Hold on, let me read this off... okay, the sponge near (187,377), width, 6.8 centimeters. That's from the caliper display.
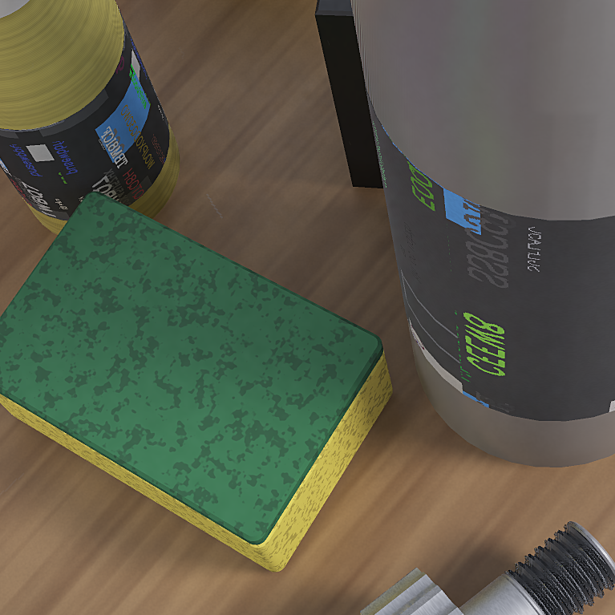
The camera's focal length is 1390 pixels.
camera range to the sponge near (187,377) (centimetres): 37.1
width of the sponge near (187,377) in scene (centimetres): 6.8
